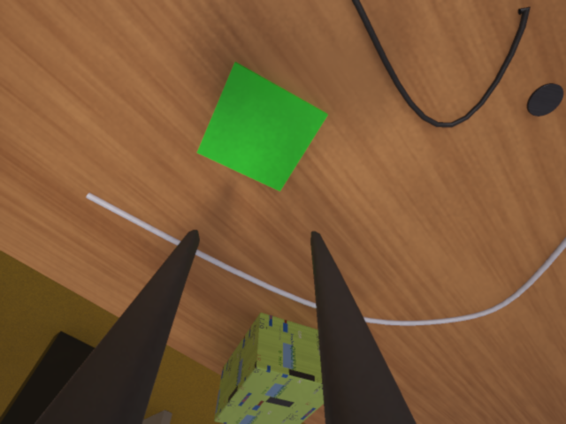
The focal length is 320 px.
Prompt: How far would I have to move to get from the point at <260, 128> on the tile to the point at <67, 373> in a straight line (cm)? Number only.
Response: 208.7

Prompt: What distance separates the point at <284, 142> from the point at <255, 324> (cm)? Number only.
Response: 18

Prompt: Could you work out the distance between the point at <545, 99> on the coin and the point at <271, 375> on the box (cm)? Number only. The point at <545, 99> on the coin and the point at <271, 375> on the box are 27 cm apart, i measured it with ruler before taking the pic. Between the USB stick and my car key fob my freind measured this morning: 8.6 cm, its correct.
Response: 27

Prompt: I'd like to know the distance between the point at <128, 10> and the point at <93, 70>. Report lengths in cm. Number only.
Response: 4

